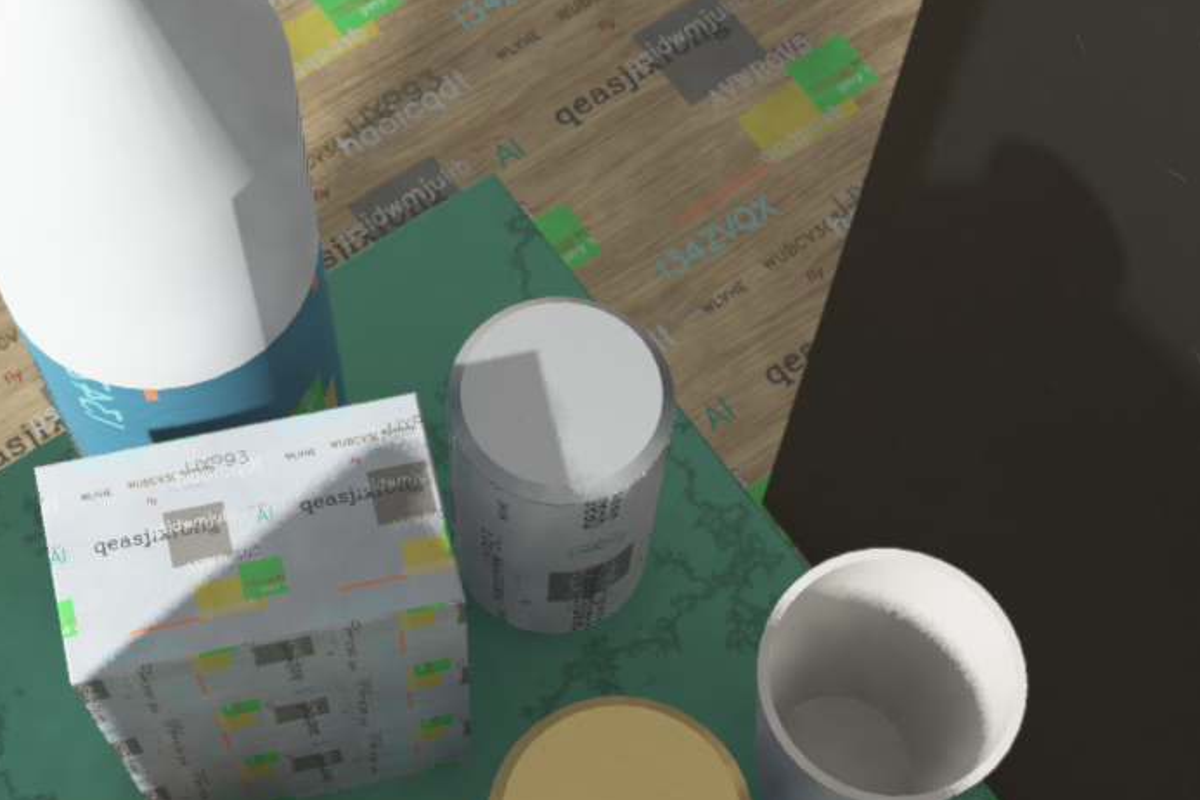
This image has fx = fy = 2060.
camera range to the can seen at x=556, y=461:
58.4 cm.
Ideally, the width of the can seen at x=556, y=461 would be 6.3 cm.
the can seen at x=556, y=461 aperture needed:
6.2 cm.
